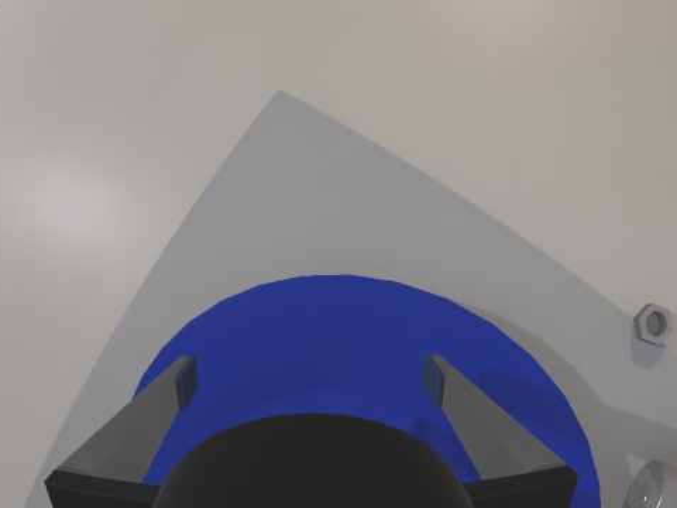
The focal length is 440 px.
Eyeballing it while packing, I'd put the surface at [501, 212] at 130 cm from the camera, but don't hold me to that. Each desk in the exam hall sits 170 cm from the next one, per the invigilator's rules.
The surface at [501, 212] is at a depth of 19.4 cm.
